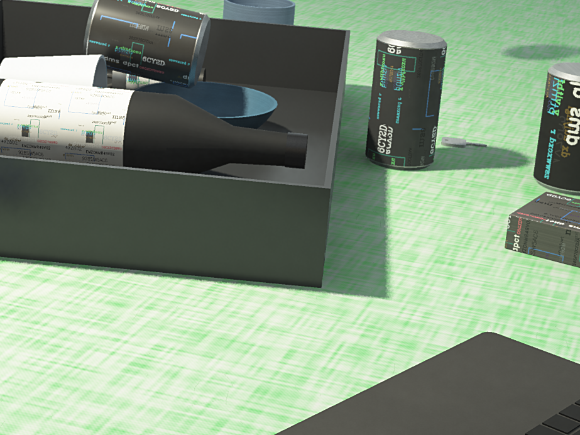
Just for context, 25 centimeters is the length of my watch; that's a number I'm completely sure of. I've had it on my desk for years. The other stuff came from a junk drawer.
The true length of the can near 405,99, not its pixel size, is 13 centimeters.
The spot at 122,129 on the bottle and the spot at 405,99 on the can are 28 centimeters apart.
